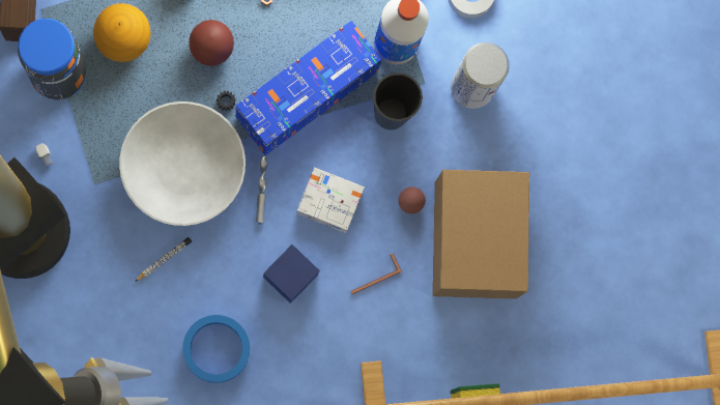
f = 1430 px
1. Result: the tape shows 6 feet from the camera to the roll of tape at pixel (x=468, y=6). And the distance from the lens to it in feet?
6 feet, as you mentioned.
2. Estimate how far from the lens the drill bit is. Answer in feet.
6 feet from the camera.
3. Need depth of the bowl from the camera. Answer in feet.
The depth is 6 feet.
